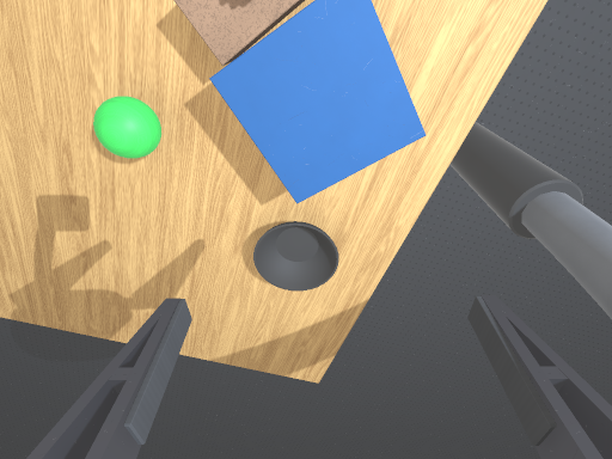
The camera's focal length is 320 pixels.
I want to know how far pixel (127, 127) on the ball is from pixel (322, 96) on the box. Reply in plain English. The distance is about 20.4 centimeters.
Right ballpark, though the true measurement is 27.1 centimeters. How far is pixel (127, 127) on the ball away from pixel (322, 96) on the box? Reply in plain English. It comes to 27.1 centimeters.
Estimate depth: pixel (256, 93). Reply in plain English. Depth: 38.1 centimeters.
